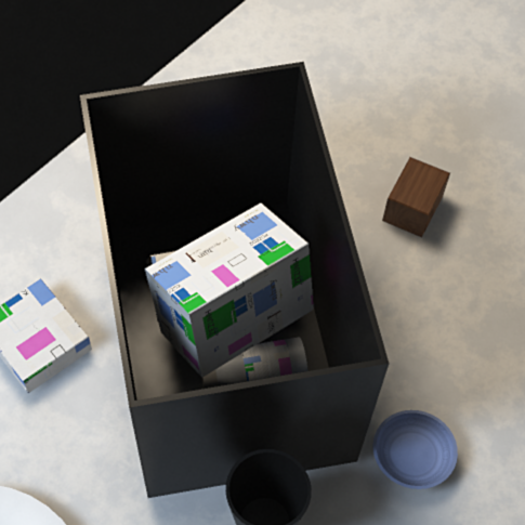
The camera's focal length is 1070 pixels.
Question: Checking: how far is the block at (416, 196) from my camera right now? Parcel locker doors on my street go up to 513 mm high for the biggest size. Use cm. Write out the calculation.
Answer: True span ≈ 7.1 cm
Endpoints: (401, 229), (428, 165)
Apparent span = √((428 − 401)² + (229 − 165)²) = 69 px
Depth = focal length × true span / apparent span = 1070 × 7.1 / 69 = 110.1 cm
